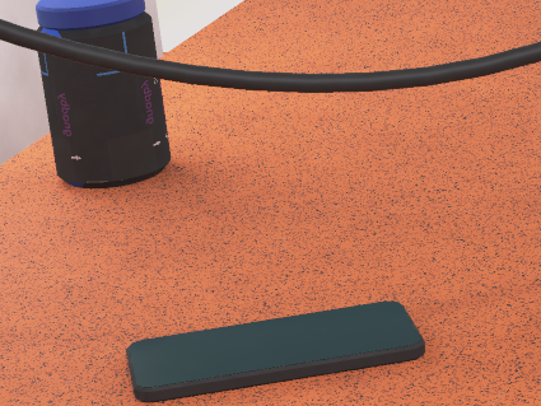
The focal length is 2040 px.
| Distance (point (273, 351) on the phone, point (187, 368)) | 4.4 cm |
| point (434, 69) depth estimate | 81.2 cm |
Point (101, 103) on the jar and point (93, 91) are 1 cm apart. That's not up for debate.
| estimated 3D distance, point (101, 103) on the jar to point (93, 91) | 1 cm |
